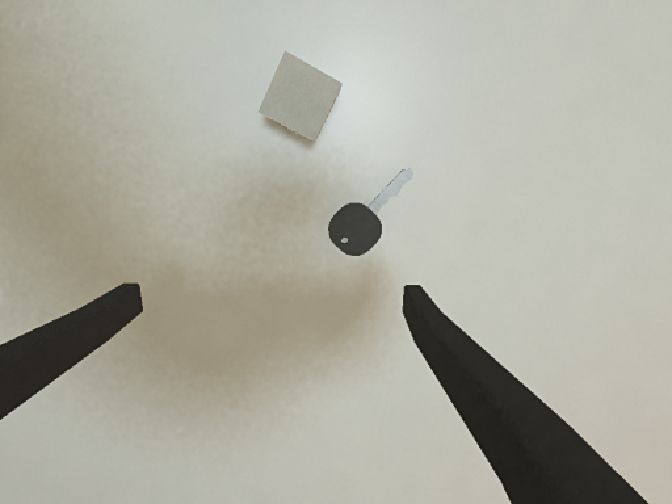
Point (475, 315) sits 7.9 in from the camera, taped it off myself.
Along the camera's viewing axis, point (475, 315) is 7.9 in out.
